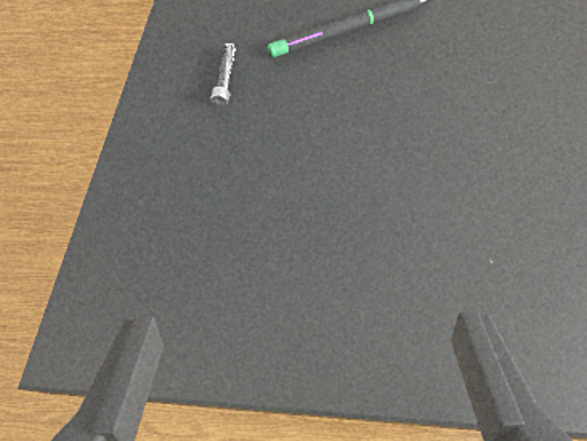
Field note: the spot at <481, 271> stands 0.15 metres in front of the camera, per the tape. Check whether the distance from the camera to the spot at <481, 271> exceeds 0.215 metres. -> No.
